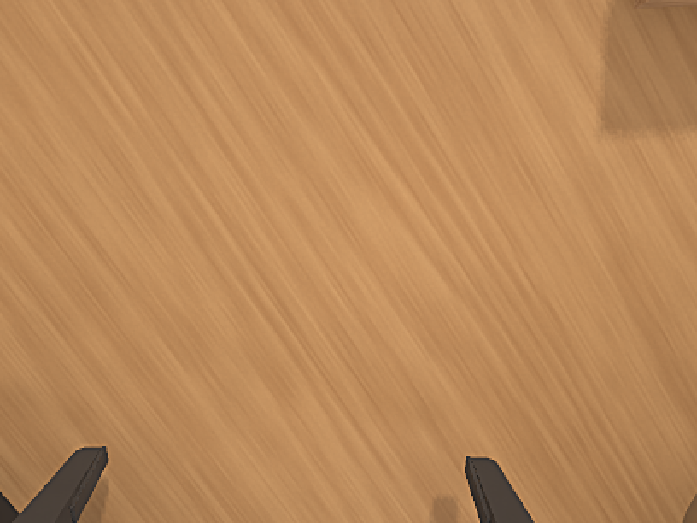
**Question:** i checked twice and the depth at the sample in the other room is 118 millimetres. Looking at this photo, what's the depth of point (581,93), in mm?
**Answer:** 146

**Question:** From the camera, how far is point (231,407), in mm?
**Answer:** 149

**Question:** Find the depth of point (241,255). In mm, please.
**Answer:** 145

